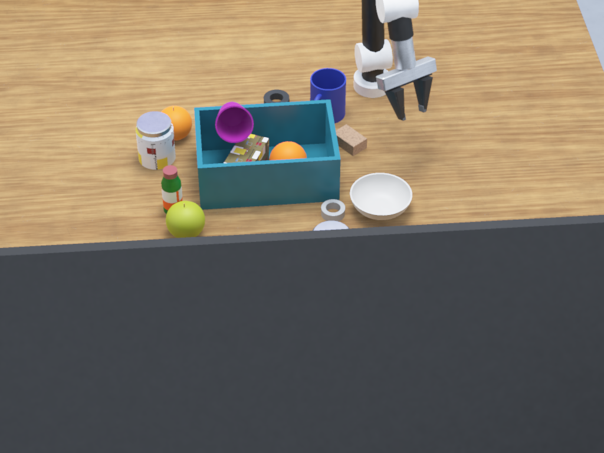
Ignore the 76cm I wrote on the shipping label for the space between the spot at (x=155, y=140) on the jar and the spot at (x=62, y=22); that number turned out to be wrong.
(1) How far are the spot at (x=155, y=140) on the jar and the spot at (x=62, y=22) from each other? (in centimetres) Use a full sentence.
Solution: The distance from the spot at (x=155, y=140) on the jar to the spot at (x=62, y=22) is 63cm.
